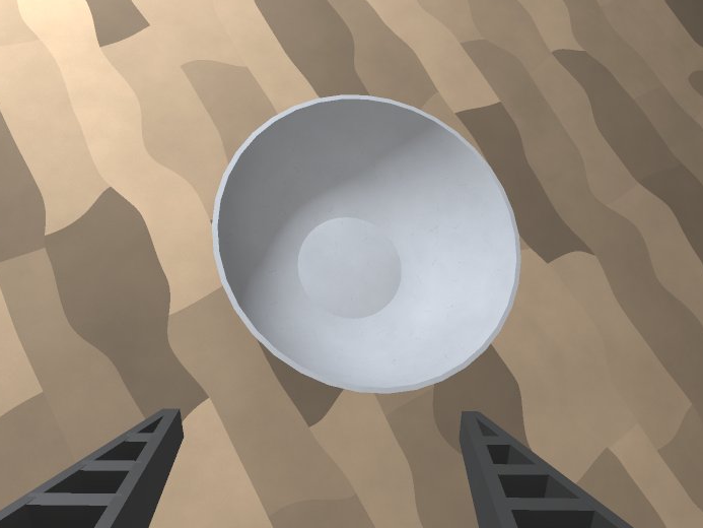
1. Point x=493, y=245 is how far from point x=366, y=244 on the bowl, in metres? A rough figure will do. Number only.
0.09
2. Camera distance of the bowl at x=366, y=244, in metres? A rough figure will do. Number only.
0.37
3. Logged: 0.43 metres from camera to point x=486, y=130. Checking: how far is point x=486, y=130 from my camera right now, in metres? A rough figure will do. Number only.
0.43
